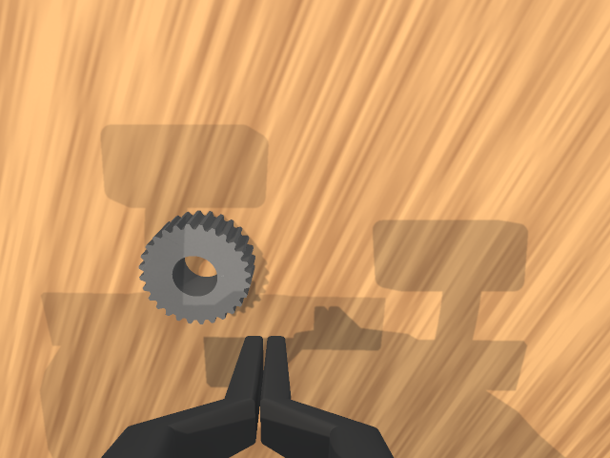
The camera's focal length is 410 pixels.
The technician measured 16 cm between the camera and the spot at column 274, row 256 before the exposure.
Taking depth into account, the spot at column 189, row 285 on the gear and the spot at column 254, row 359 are 6.6 cm apart.
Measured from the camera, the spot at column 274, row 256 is 16 cm away.
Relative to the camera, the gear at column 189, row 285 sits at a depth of 15.3 cm.
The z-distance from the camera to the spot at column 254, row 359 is 9.5 cm.
